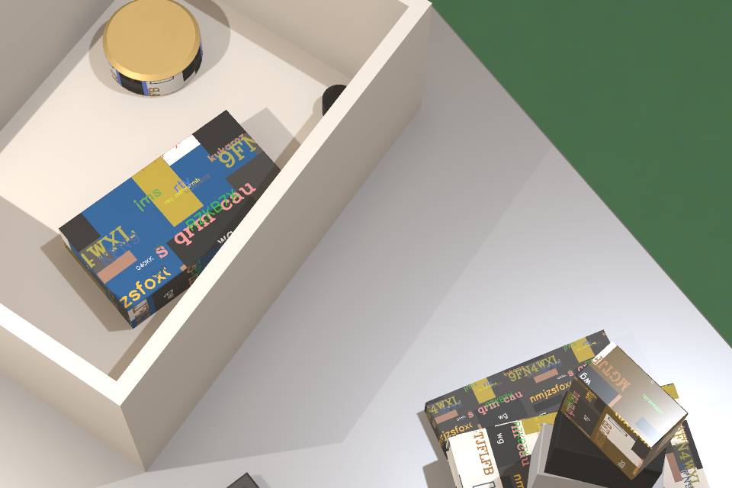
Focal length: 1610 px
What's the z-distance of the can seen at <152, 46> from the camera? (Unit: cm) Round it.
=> around 140cm
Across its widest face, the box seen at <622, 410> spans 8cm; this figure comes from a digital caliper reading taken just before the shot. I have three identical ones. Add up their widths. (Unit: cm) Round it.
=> 24cm
